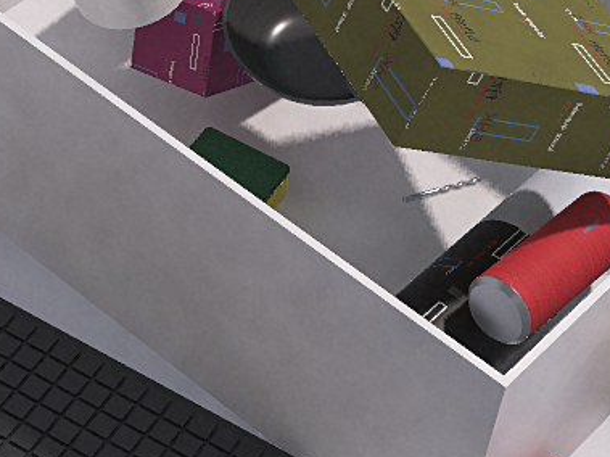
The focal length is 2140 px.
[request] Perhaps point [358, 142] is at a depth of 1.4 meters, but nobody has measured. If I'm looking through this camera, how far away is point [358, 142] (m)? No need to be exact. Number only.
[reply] 1.7
